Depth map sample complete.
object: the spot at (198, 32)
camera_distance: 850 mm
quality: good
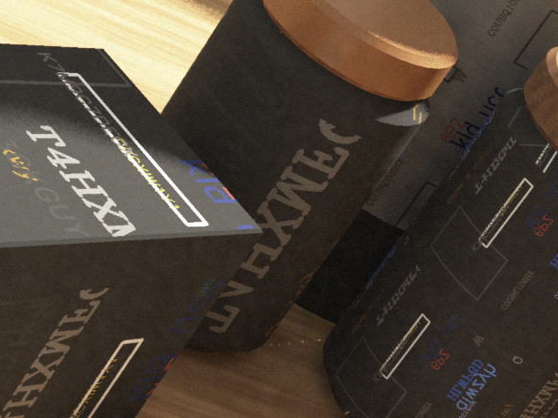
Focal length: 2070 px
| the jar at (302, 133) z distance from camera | 607 mm |
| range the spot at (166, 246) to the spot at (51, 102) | 54 mm |
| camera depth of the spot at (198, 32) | 850 mm |
